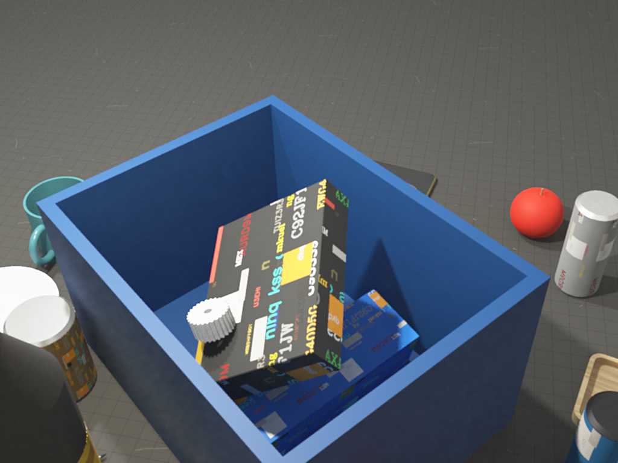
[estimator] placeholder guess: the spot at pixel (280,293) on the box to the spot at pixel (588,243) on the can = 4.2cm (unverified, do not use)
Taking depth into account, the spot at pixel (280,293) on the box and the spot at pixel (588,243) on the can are 39.4cm apart.
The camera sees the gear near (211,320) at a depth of 67.9cm.
